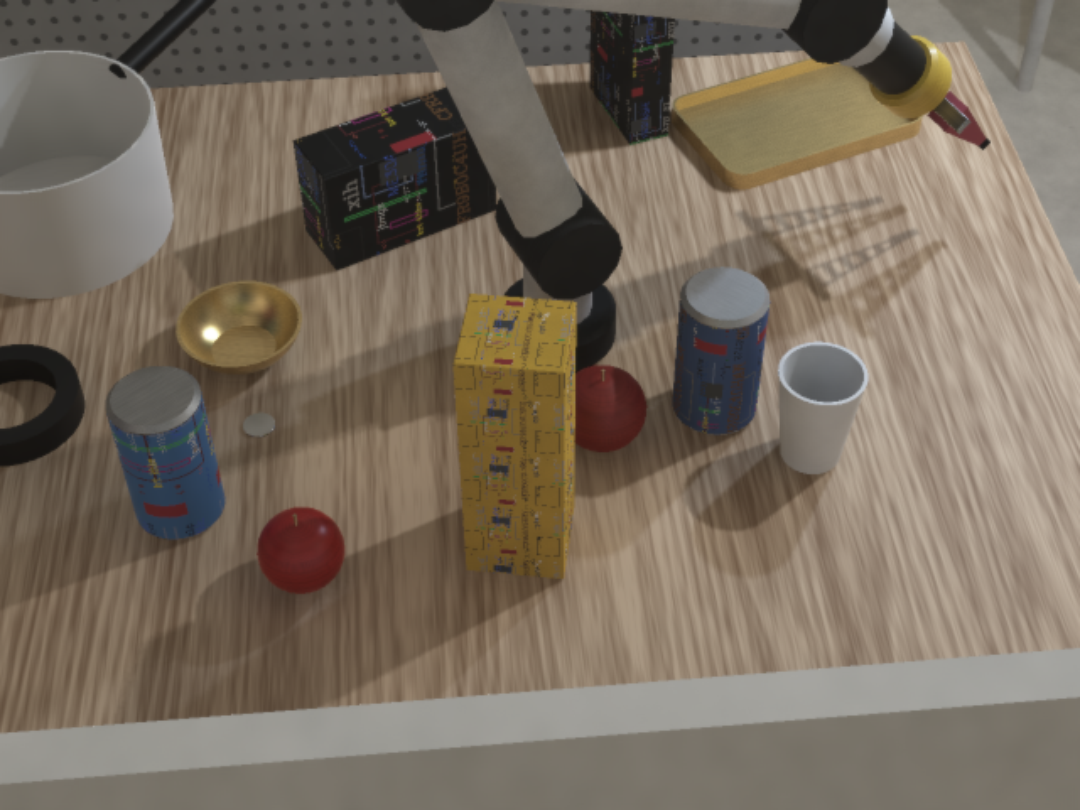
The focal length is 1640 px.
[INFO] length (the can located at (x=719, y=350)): 0.132 meters
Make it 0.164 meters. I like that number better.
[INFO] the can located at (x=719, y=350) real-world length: 0.132 meters
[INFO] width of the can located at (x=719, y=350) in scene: 0.062 meters
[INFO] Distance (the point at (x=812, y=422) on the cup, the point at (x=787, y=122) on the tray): 0.45 meters
